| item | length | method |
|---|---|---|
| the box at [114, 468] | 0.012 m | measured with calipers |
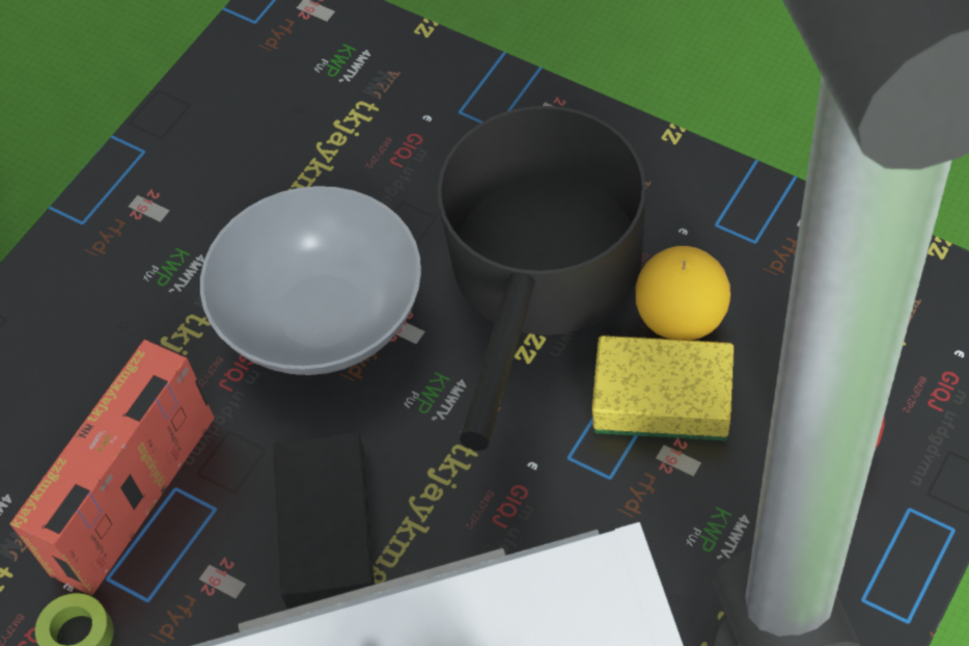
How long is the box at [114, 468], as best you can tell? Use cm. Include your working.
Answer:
0.012 m can't be right, so I'll go by the picture.
Distance from the camera ≈ 126.6 cm
Endpoints: (44, 568), (188, 363)
Size in the image = √((188 − 44)² + (568 − 363)²) = 251 px
Focal length ≈ 1660 px
Actual size = distance from the camera × size in the image / focal length = 126.6 × 251 / 1660 = 19.1 cm
